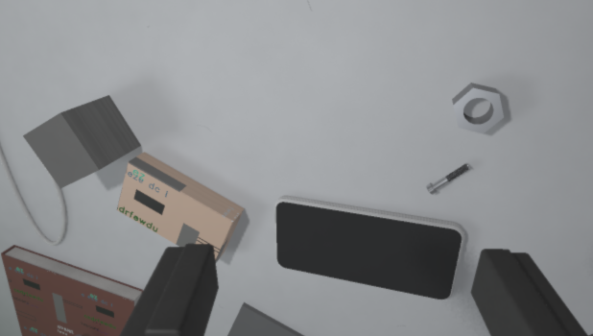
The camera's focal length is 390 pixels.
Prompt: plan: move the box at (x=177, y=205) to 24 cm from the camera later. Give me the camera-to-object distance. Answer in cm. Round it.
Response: 32

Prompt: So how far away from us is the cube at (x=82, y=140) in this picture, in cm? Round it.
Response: 29

